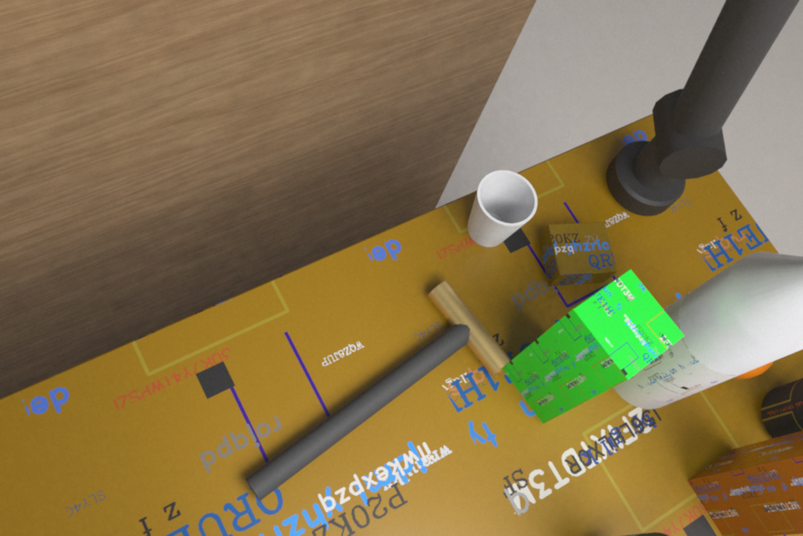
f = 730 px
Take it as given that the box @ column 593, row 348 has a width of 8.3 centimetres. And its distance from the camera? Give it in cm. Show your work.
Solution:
Actual size ≈ 8.3 cm (your figure)
Edges: (564, 316), (617, 384)
Apparent size = sqrt((617 - 564)^2 + (384 - 316)^2) = 86 px
Depth = focal length * actual size / apparent size = 730 * 8.3 / 86 = 70.5 cm
